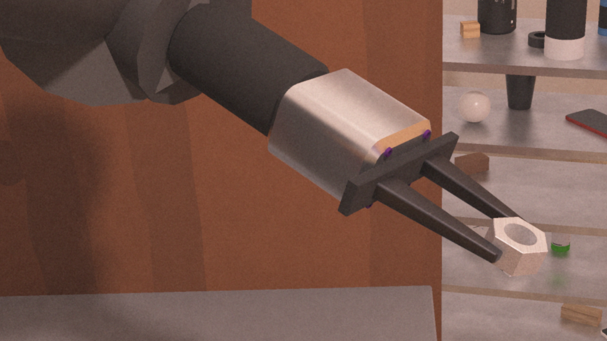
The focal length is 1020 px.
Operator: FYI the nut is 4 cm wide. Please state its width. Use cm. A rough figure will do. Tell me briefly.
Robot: 4 cm wide.
